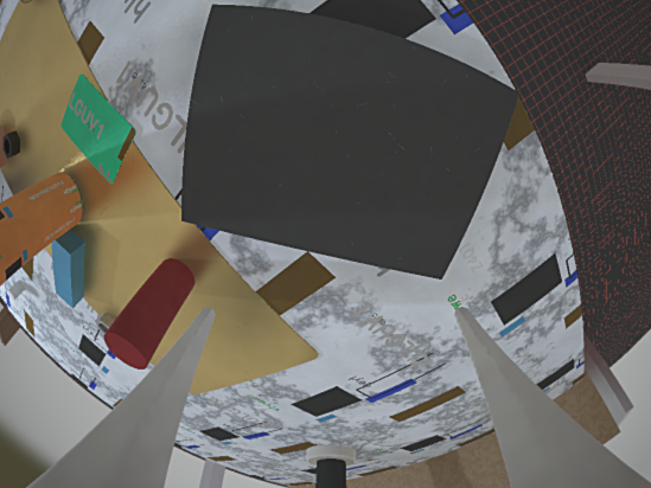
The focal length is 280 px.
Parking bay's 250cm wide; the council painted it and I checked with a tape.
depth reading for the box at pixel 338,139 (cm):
14
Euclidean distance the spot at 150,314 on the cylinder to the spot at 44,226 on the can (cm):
12
